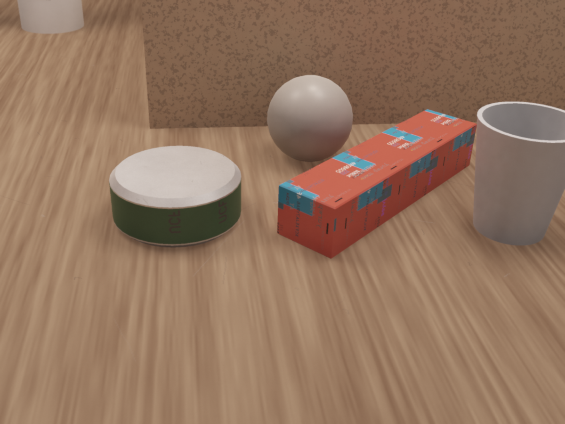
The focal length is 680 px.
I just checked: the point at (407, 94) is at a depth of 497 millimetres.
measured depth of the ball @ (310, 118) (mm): 410
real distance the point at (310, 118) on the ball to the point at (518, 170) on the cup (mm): 128
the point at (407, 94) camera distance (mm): 497
